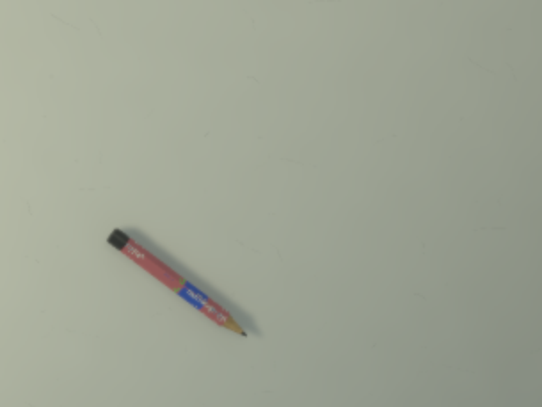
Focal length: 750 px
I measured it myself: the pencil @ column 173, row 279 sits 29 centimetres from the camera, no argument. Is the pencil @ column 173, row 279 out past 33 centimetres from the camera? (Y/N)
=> N.
